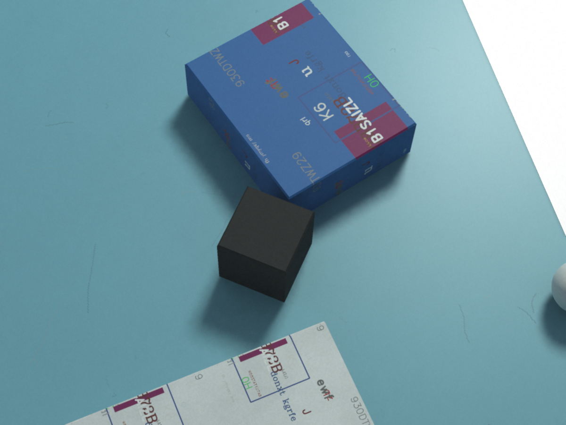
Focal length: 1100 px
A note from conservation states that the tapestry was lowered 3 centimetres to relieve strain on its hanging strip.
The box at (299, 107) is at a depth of 53.8 centimetres.
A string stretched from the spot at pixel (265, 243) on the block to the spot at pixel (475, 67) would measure 16.9 centimetres.
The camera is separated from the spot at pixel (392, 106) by 54 centimetres.
